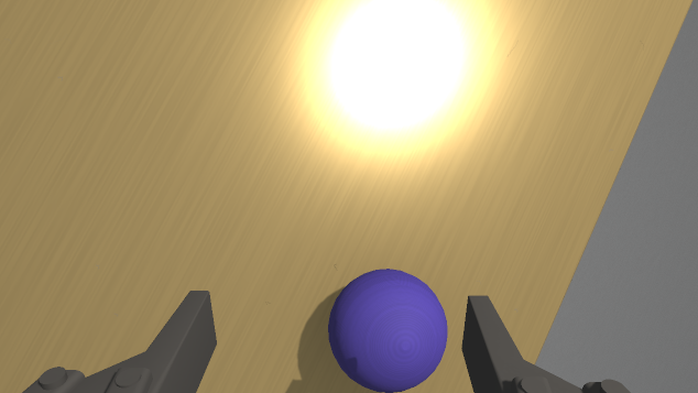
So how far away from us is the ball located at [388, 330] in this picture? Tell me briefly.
Estimated at 17 cm.
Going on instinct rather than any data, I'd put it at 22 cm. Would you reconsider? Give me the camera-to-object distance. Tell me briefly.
It's about 17 cm away.
